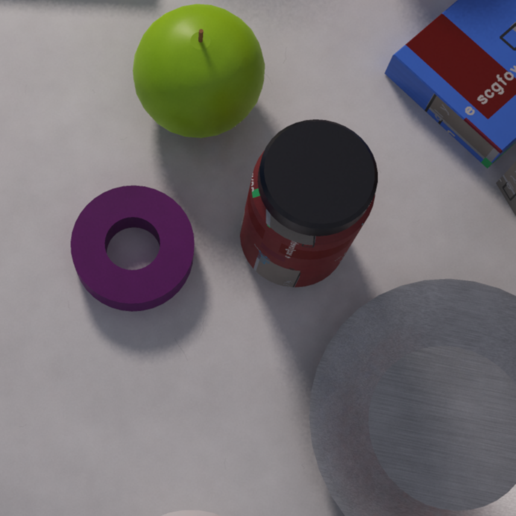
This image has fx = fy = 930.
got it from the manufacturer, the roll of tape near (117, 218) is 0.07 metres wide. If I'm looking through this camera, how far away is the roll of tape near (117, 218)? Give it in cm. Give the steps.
True span: about 7.0 cm (your figure)
Edges: (70, 242), (192, 254)
Span in pixels = sqrt((192 - 70)^2 + (254 - 242)^2) = 123 px
Distance = focal length * true span / span in pixels = 930 * 7.0 / 123 = 52.9 cm
